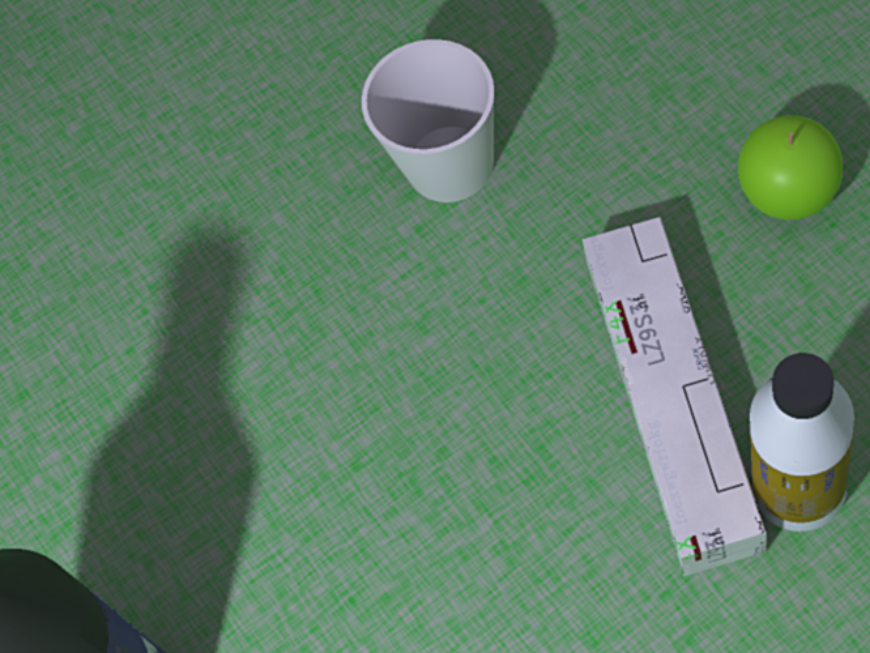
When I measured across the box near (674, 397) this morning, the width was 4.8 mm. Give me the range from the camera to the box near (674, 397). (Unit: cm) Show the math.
4.8 mm can't be right, so I'll go by the picture.
Actual size: about 4.8 cm
Edge pixels: (633, 408), (715, 382)
Size in pixels = sqrt((715 - 633)^2 + (408 - 382)^2) = 86 px
Focal length: about 1820 px
Distance = focal length * actual size / size in pixels = 1820 * 4.8 / 86 = 101.6 cm
